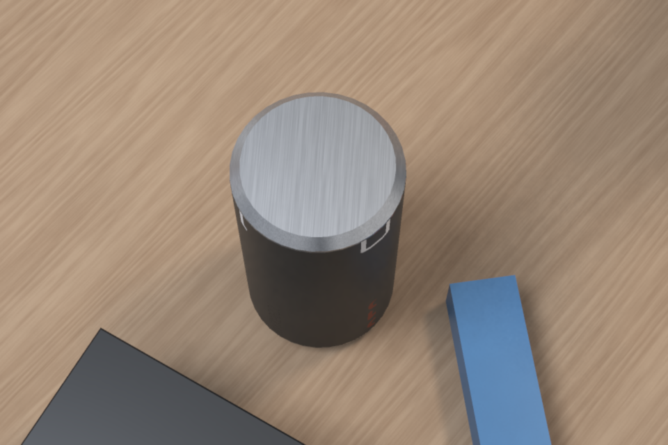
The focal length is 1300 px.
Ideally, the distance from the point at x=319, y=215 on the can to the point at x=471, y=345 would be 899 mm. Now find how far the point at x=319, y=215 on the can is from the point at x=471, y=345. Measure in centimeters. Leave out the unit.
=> 12
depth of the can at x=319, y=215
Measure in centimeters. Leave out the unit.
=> 47.2
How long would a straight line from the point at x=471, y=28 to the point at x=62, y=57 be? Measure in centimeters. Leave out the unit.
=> 20.2
